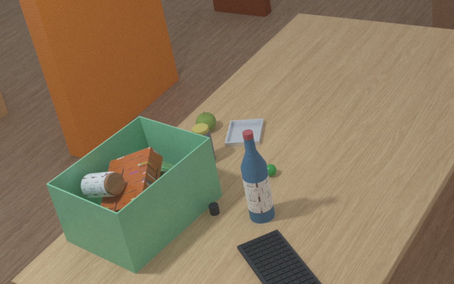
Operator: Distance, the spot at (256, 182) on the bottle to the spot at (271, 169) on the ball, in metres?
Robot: 0.25
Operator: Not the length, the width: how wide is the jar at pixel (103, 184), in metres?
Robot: 0.07
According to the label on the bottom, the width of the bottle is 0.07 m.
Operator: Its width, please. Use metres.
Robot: 0.07
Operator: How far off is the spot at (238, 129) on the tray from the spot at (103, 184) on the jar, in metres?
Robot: 0.62
